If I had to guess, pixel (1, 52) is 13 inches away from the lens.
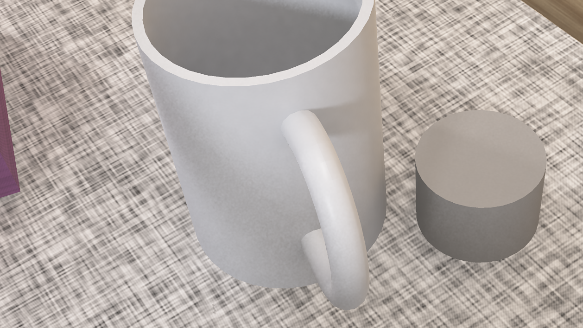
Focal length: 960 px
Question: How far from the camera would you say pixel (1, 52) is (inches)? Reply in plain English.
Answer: 15.5 inches.

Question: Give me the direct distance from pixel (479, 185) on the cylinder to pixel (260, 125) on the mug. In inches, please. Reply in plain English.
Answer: roughly 3 inches

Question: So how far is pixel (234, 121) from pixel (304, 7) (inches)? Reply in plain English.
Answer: ~2.5 inches

